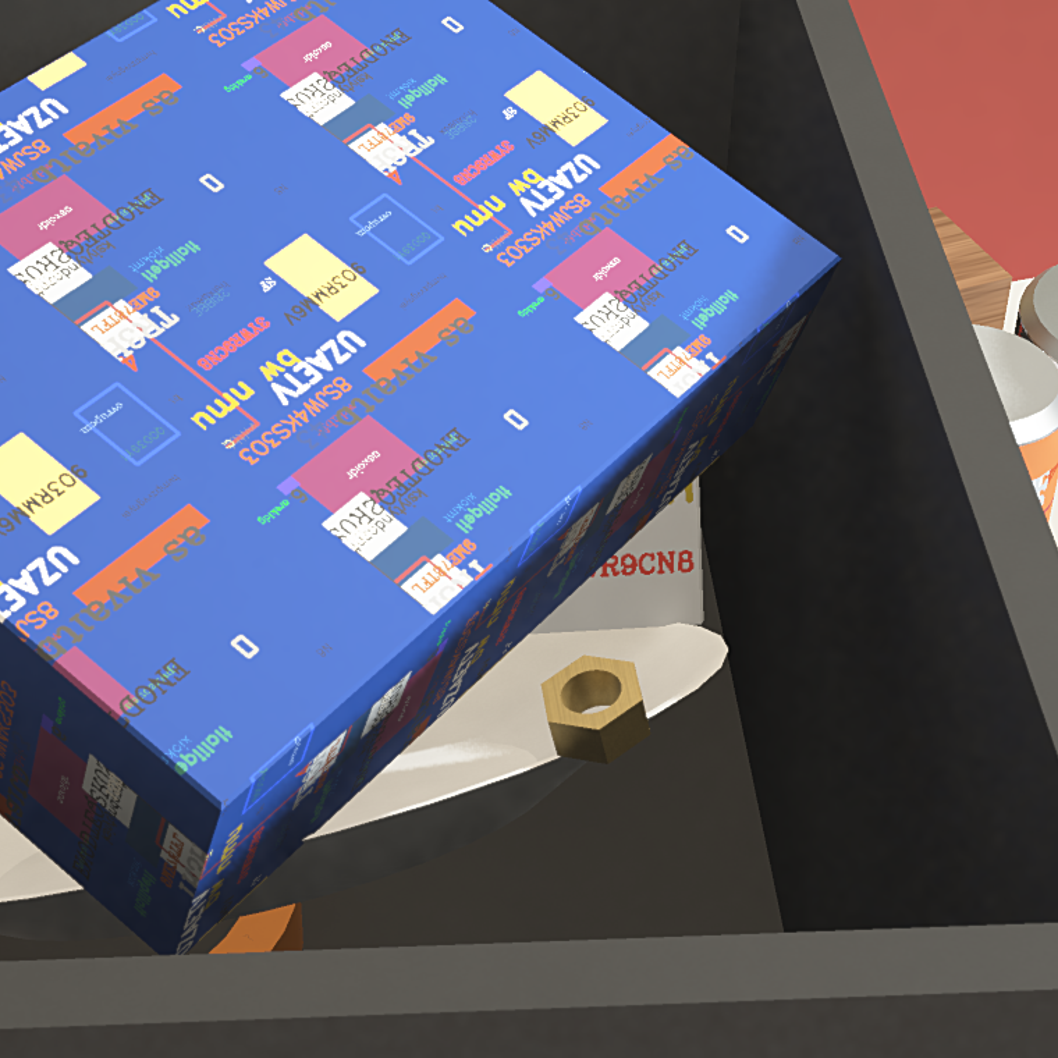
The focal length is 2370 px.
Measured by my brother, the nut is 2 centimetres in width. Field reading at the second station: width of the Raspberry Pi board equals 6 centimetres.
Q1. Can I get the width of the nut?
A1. 2 centimetres

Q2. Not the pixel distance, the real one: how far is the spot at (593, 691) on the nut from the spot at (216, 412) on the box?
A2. 10 centimetres

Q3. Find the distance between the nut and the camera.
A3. 50 centimetres

